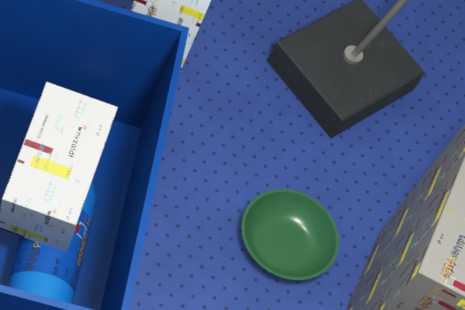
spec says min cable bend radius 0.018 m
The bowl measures 0.09 m across.
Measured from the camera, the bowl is 1.4 m away.
